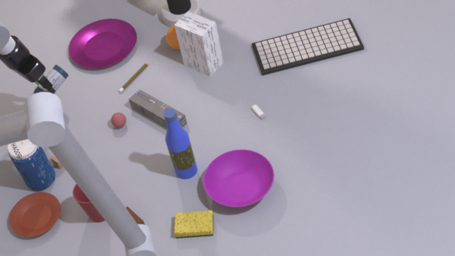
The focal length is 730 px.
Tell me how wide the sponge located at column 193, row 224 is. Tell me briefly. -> Probably around 0.07 metres.
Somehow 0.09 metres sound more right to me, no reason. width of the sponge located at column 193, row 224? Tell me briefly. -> The sponge located at column 193, row 224: about 0.07 metres.
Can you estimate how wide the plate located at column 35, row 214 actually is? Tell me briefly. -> Somewhere near 0.14 metres.
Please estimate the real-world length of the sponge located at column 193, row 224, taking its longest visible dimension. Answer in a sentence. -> It measures roughly 0.1 metres.
